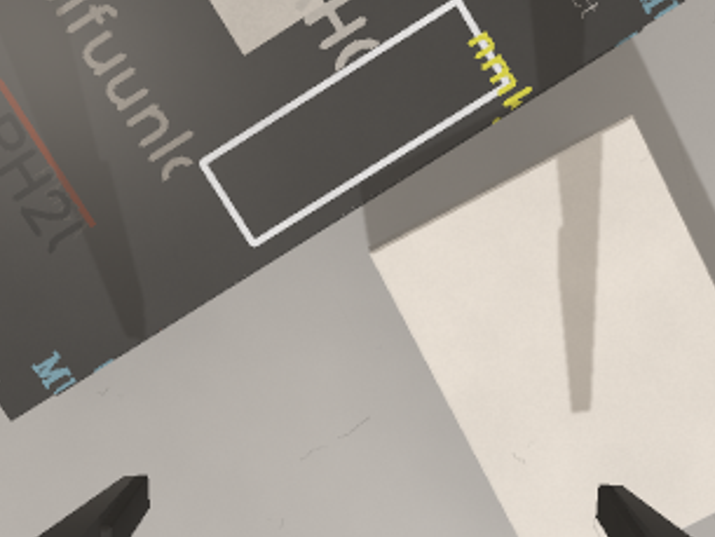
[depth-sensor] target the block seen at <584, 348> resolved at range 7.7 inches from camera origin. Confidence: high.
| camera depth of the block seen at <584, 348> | 7.7 inches. |
